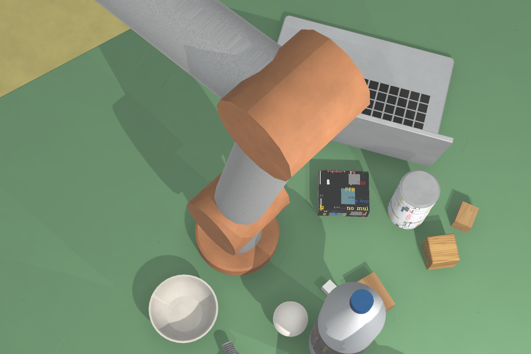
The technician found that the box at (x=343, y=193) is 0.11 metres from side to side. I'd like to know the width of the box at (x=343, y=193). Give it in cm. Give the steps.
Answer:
True size ≈ 11.0 cm (your figure)
So the width is 11.0 cm.
